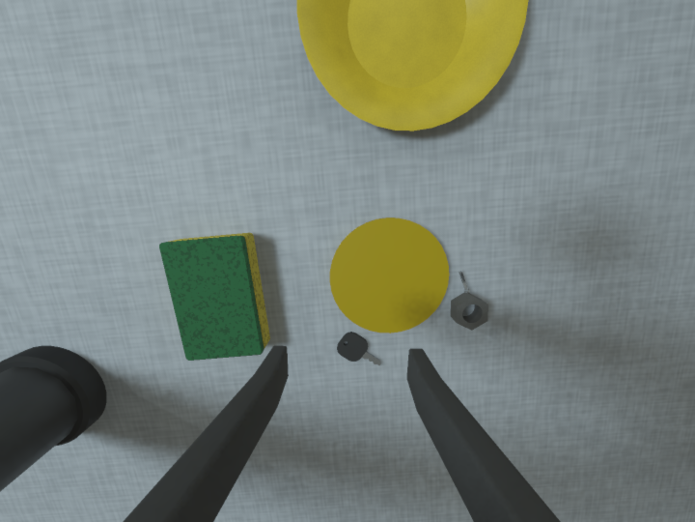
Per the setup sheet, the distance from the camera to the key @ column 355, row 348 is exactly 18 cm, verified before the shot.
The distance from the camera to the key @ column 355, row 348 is 18 cm.
